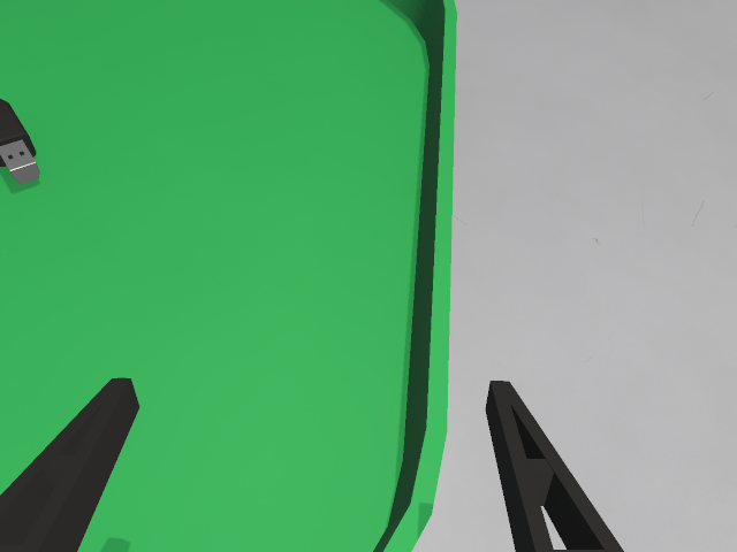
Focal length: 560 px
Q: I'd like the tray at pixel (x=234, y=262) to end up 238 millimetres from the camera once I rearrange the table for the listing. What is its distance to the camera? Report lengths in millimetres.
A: 185 millimetres
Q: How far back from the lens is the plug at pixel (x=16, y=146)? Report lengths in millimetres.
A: 186 millimetres
